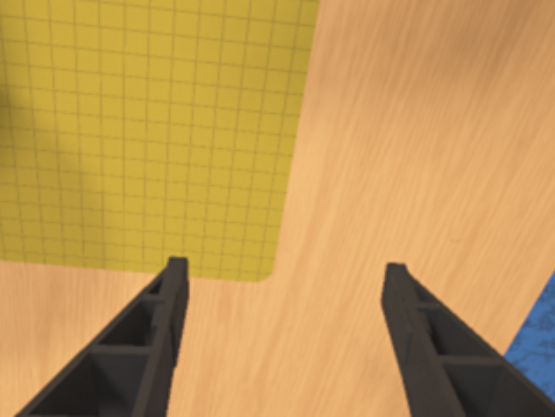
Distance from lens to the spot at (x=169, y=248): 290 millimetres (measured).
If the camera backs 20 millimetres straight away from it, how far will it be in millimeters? 310 millimetres
